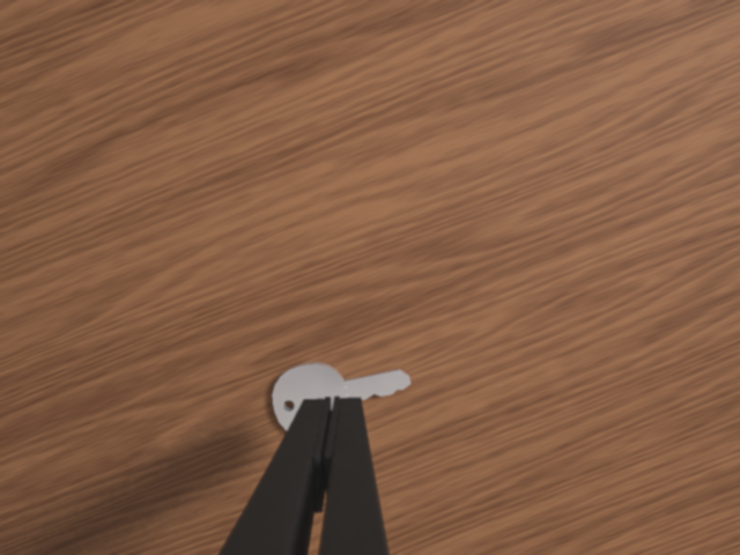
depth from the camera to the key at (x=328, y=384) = 150 mm
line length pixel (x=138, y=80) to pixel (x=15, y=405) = 120 mm
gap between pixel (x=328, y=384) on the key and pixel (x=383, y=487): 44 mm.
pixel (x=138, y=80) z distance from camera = 140 mm
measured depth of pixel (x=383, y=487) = 156 mm
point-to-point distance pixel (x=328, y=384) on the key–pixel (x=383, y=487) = 44 mm
